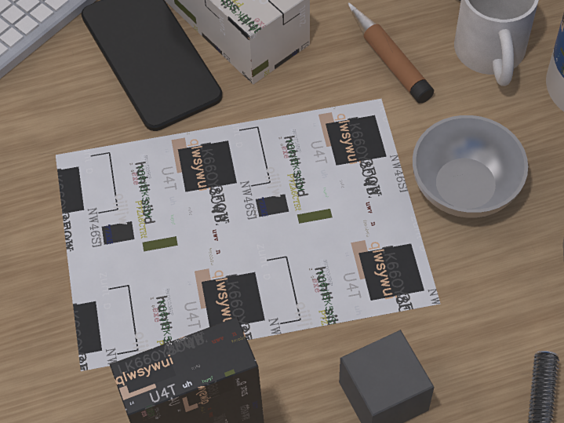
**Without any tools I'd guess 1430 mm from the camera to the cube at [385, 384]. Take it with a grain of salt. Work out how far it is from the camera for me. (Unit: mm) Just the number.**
893

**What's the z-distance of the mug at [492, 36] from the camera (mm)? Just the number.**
1050

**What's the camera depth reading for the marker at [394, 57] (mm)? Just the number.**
1087

